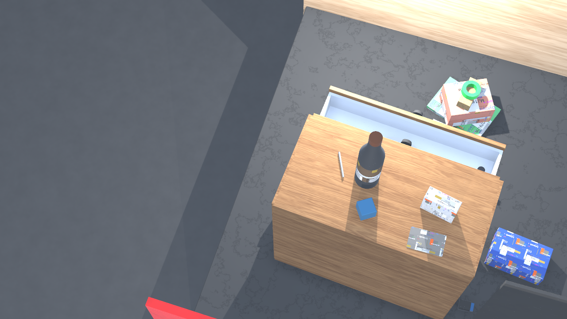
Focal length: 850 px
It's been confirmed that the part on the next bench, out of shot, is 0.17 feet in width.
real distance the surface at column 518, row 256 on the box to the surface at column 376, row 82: 2.3 feet.
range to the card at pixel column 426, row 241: 6.6 feet.
